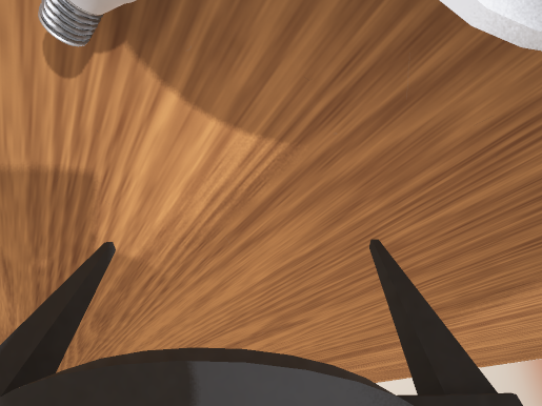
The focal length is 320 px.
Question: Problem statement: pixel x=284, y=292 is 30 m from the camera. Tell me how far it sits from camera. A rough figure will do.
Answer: It looks closer to 30 cm, so I'd double-check that 30 m.

